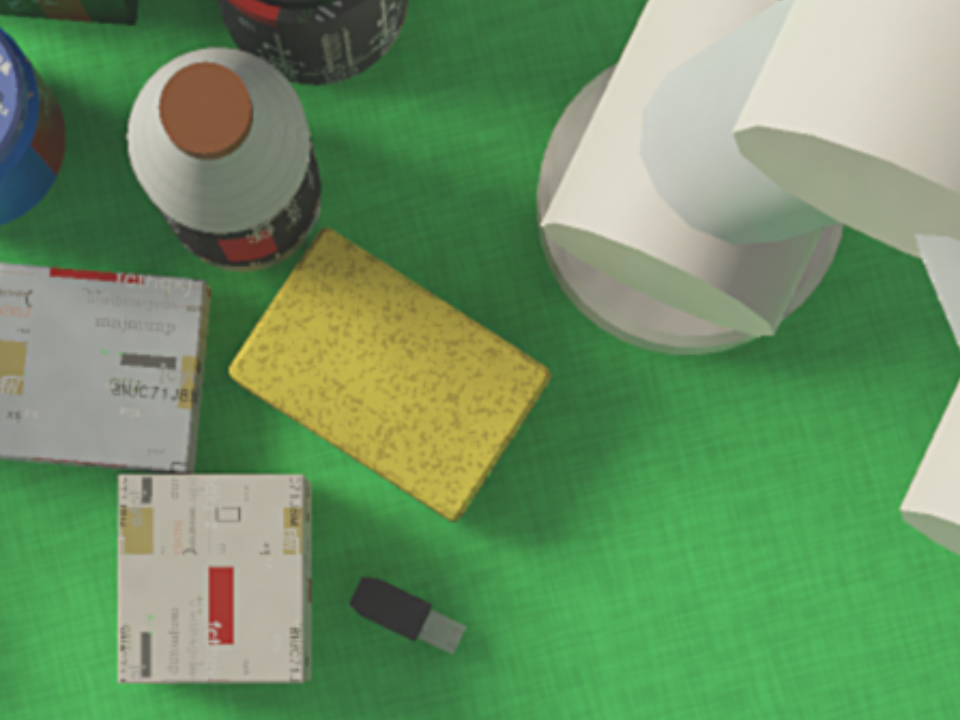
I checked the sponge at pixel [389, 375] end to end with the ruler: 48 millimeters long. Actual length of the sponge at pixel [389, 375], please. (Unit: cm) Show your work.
True span ~ 4.8 cm (from the question)
There's nothing to calculate: the length is 4.8 cm.
